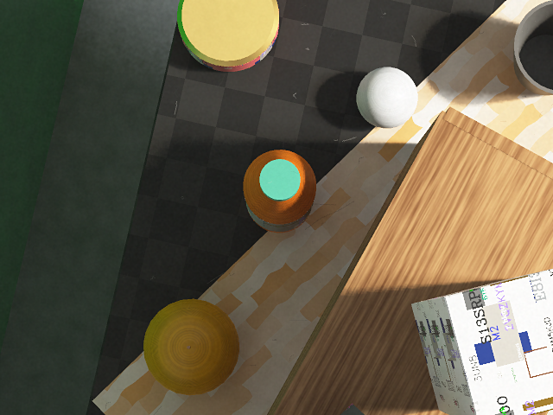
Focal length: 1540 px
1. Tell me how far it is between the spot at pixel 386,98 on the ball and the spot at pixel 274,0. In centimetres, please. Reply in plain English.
I'd say 12.6 cm.
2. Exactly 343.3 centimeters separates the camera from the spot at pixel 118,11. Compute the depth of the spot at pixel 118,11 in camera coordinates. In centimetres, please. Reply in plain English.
The camera is 343.3 cm from the spot at pixel 118,11.
